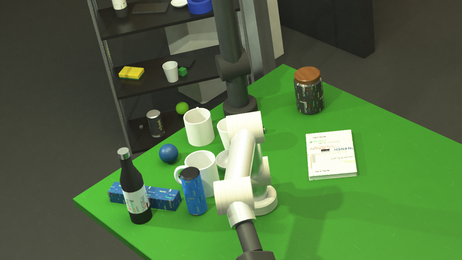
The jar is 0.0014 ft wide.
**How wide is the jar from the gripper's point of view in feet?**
That 0.0014 ft doesn't fit this picture. I'd estimate 0.3 ft.

